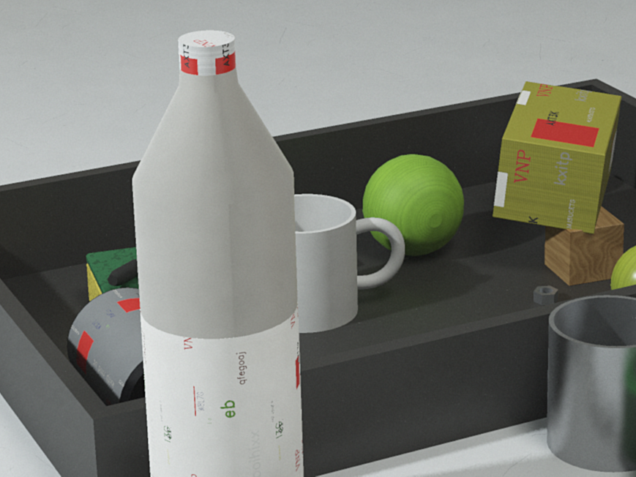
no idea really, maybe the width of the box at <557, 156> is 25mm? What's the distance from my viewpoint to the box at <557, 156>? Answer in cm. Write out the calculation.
Actual size ≈ 8.3 cm
Endpoints: (501, 147), (611, 165)
Size in pixels = √((611 - 501)² + (165 - 147)²) = 111 px
Focal length ≈ 2030 px
Distance from the camera = focal length × actual size / size in pixels = 2030 × 8.3 / 111 = 151.8 cm
